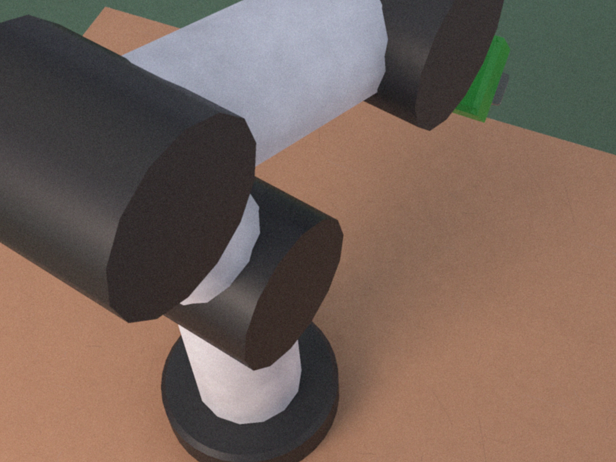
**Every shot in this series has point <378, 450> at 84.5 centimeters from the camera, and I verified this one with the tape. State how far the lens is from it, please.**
84.5 centimeters

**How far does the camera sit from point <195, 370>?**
77.9 centimeters

